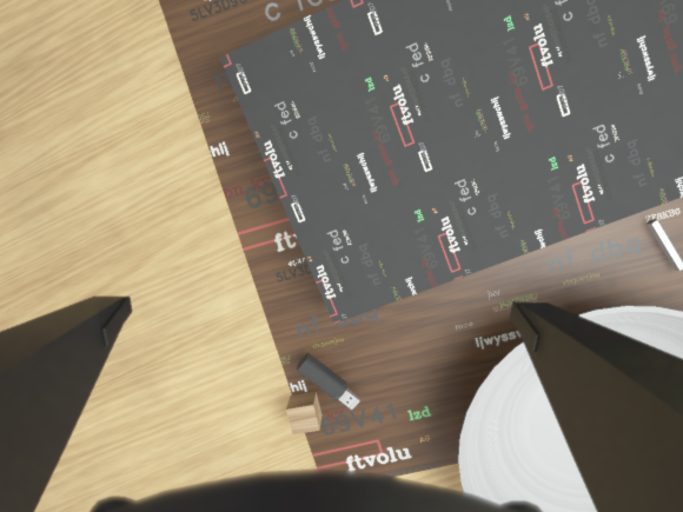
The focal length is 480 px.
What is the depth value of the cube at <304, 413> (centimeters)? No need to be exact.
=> around 30 centimeters
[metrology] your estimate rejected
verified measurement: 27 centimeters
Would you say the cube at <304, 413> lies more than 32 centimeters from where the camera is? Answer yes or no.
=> no
